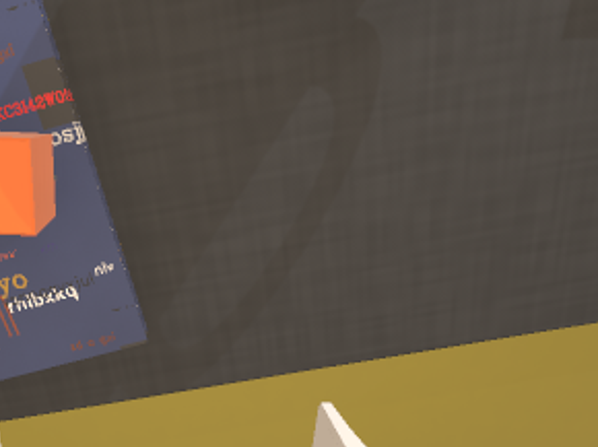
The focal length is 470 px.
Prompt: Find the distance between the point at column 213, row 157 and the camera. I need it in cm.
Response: 20.8 centimetres

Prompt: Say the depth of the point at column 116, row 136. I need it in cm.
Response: 19.4 centimetres

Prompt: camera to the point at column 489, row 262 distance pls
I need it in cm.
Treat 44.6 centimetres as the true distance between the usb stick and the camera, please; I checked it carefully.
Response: 25.7 centimetres

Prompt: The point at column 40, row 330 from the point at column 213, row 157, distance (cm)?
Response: 11.1 centimetres

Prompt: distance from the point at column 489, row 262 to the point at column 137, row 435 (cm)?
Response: 117.9 centimetres

